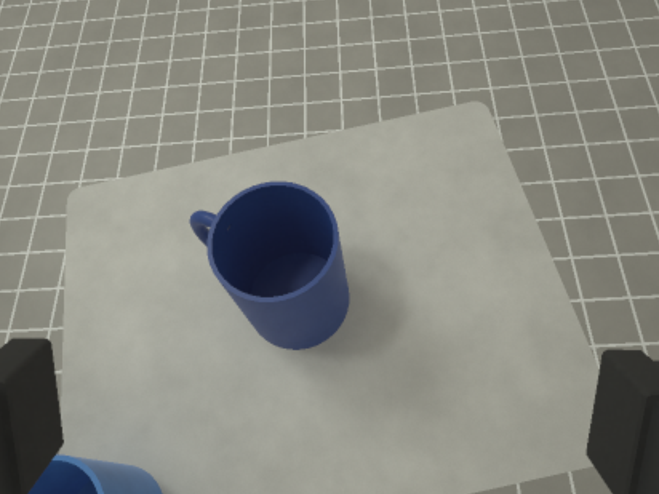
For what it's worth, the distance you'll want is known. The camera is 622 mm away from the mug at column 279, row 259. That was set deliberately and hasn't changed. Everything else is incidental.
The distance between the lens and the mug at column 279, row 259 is 622 mm.
